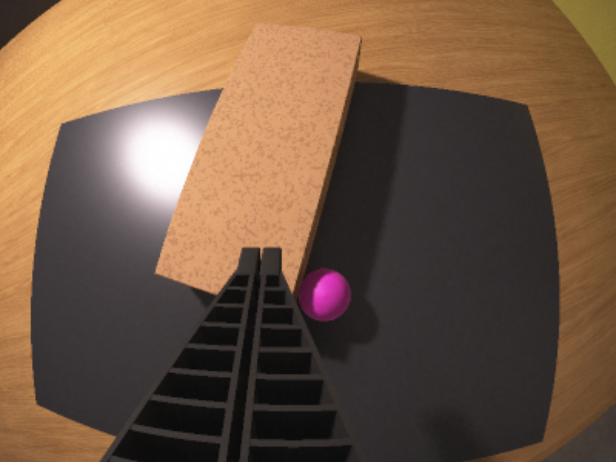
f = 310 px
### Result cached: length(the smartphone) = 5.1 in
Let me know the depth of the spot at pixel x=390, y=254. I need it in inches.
roughly 10 in

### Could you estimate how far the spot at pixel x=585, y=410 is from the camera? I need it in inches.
roughly 8.1 in

